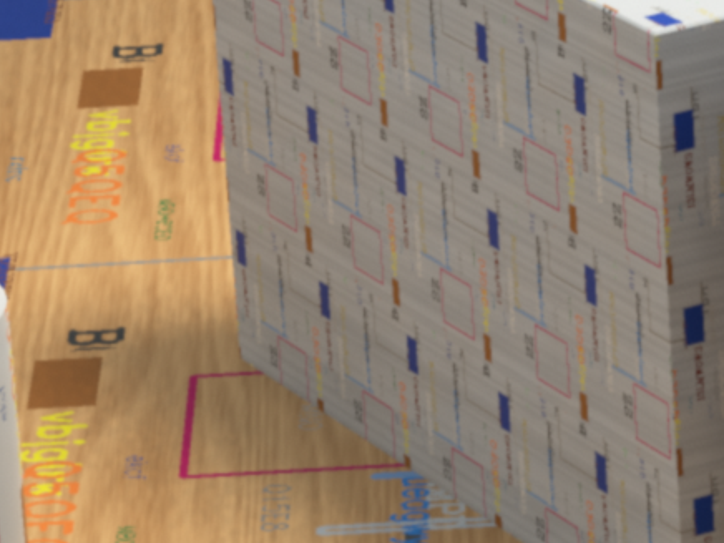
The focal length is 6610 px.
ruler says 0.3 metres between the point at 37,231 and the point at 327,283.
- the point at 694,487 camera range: 2.52 metres.
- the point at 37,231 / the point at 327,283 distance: 0.3 metres.
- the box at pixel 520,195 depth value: 2.58 metres.
